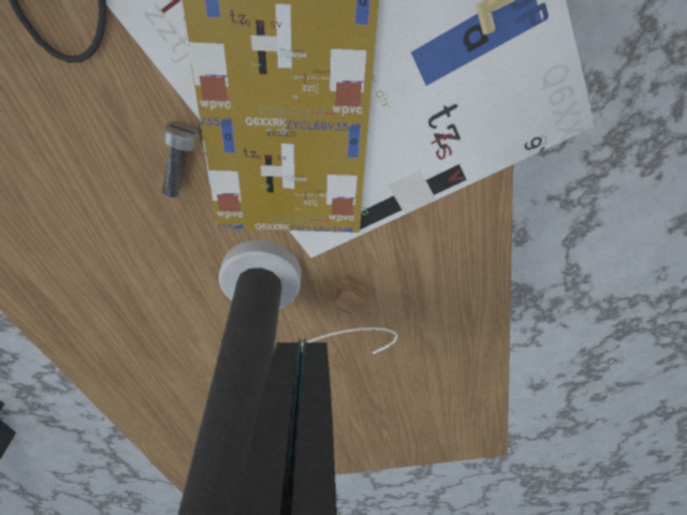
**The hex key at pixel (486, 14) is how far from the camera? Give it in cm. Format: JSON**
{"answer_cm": 35.1}

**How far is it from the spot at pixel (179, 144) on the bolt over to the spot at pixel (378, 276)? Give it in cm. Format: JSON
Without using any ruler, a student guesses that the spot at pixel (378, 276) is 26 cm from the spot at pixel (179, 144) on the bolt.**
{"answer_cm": 25.8}

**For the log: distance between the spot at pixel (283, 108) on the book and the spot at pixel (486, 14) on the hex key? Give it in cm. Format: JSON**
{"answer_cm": 17.7}

